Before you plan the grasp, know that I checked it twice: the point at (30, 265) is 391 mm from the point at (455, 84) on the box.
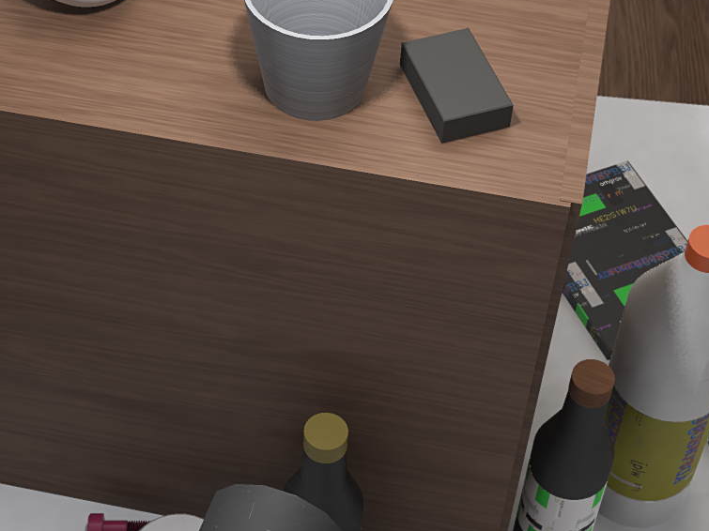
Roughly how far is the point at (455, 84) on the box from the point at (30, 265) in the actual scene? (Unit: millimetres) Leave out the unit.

391

